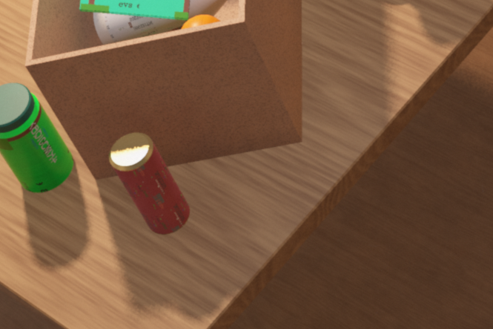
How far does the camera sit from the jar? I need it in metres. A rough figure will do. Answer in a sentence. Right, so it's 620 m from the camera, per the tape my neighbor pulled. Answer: That 620 m doesn't fit this picture. I'd estimate 2.3 m.
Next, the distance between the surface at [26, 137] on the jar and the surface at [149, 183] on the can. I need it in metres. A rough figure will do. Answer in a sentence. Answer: They're about 0.2 m apart.
